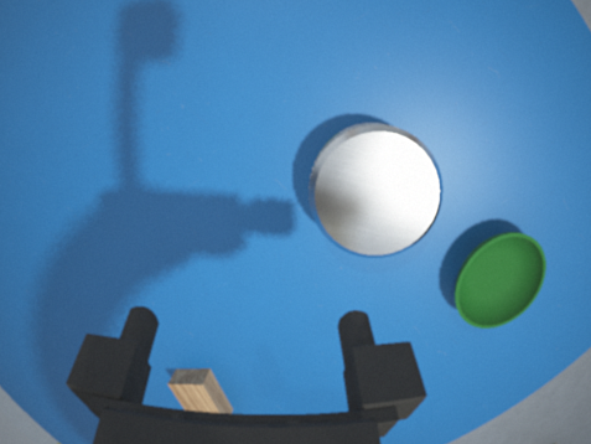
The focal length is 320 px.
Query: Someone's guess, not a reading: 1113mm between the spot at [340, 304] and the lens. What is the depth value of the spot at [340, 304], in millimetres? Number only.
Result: 258
